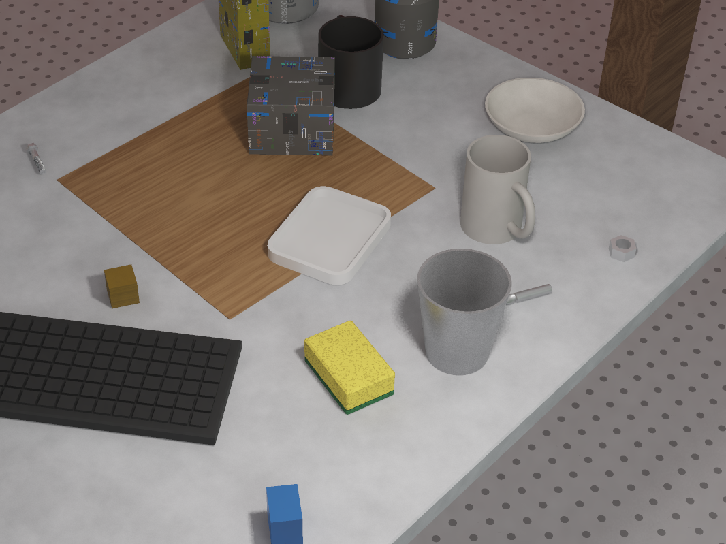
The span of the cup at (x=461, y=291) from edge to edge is 0.3 feet.
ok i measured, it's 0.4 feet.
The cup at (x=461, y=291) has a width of 0.4 feet.
